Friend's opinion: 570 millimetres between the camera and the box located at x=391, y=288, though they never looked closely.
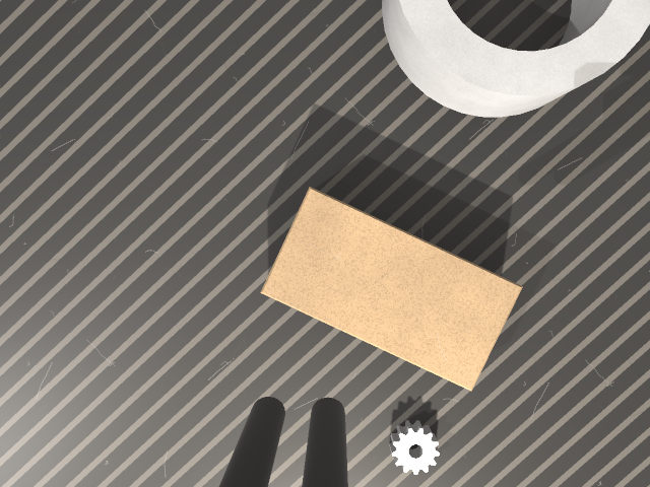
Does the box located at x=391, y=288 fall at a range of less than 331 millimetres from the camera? Yes.
